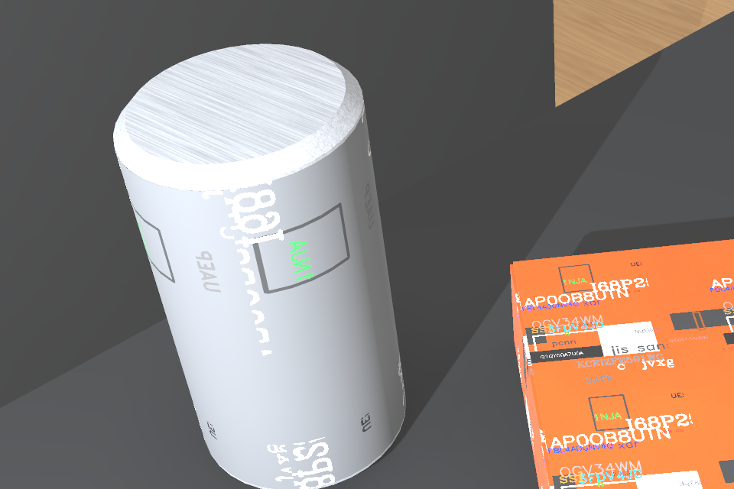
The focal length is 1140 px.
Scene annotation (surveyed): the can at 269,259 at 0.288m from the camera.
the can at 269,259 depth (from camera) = 0.288m
